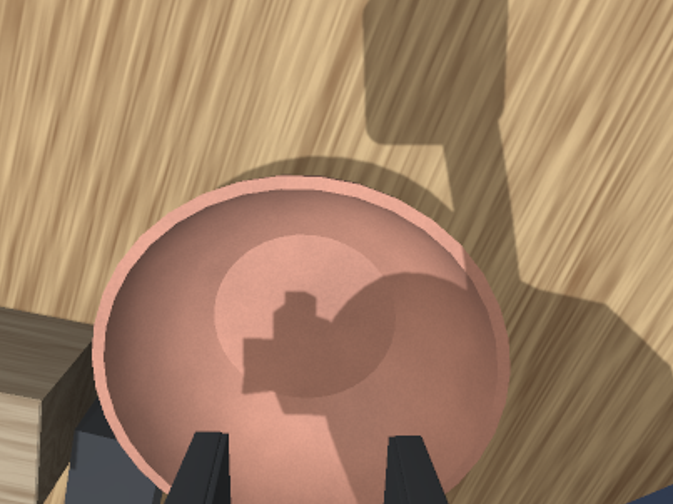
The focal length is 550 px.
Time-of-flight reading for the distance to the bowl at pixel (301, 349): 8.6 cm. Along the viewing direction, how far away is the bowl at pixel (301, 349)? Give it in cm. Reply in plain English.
The camera is 8.6 cm from the bowl at pixel (301, 349).

